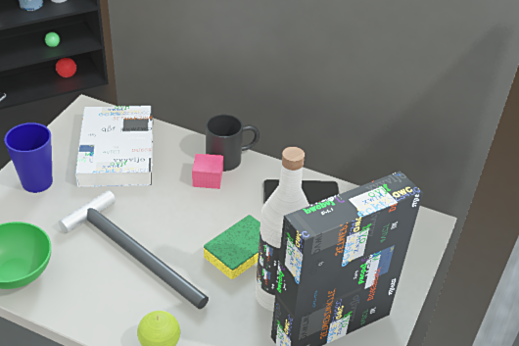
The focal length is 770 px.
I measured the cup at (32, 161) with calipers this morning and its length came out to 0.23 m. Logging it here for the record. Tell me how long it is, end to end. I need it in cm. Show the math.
True size ≈ 23.0 cm (as stated)
So the length is 23.0 cm.
